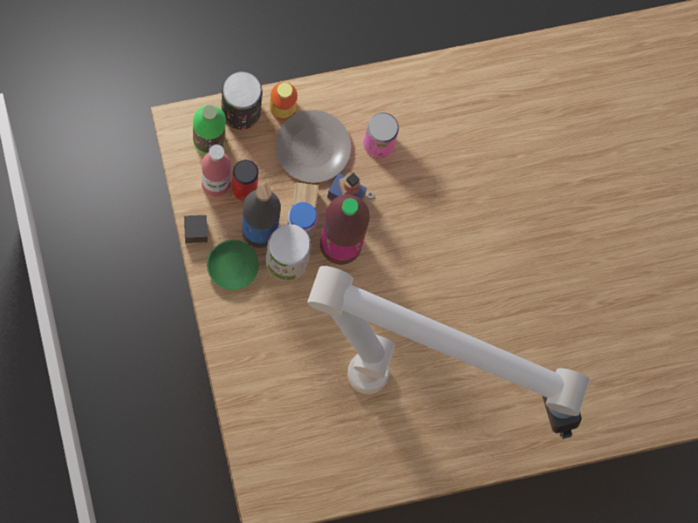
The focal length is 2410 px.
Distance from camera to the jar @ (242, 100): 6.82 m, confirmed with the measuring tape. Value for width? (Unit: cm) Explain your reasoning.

Depth = 682.0 cm (from the question)
Endpoints: (222, 100), (261, 102)
Apparent size = sqrt((261 - 222)^2 + (102 - 100)^2) = 39 px
Actual size = depth * apparent size / focal length = 682.0 * 39 / 2410 = 11.0 cm
